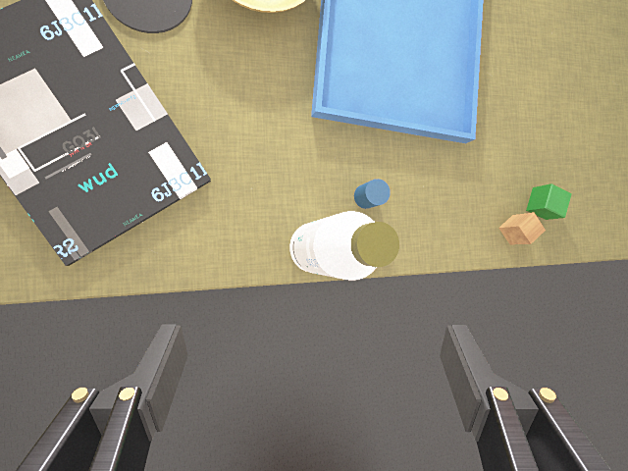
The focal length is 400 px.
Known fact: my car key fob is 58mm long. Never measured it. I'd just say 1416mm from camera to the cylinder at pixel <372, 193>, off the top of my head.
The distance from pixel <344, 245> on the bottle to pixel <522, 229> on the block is 275mm.
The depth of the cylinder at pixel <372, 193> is 409mm.
